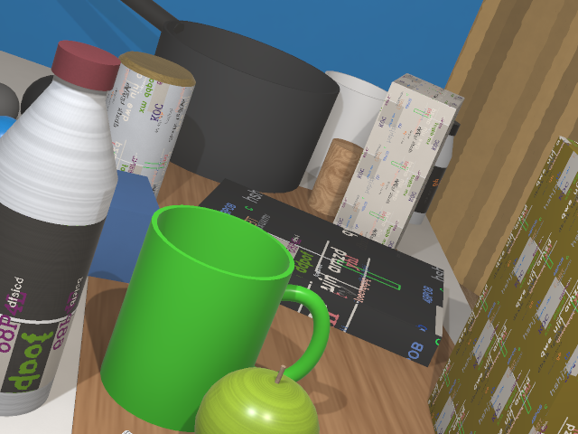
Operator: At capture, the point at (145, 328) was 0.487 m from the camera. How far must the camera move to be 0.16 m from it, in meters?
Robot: 0.327
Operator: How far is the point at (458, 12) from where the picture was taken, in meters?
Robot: 1.178
